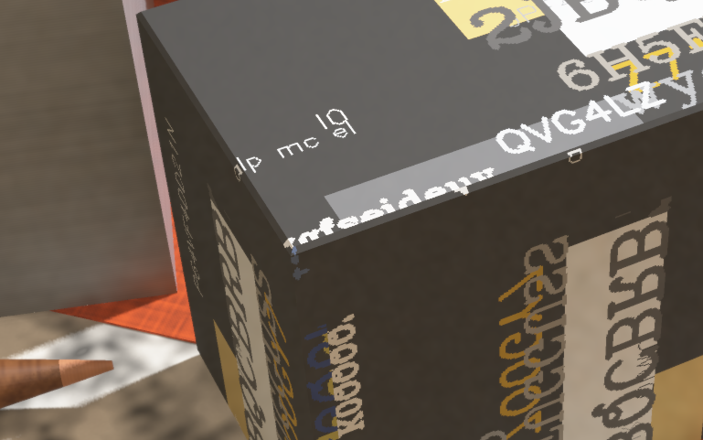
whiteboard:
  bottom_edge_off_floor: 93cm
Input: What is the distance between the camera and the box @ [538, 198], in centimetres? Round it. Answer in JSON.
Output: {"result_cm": 27}
